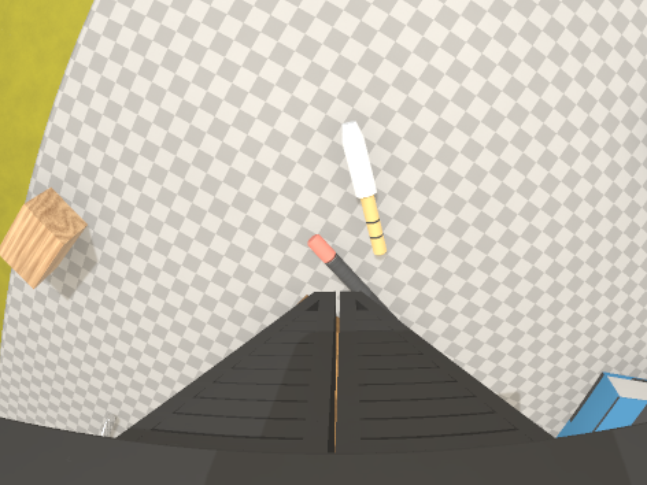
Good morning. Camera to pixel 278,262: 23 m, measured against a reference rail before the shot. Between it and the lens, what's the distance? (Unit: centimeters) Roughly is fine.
That 23 m doesn't fit this picture. I'd estimate 23 centimetres.

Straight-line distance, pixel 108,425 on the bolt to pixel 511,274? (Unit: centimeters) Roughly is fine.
about 27 centimetres

